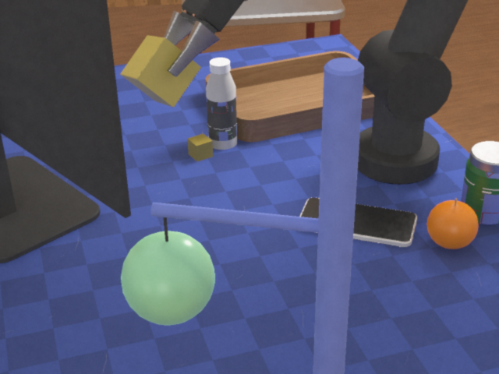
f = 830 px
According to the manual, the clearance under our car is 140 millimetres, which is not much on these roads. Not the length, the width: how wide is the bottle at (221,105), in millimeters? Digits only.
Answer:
43
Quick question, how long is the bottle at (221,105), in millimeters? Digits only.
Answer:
141
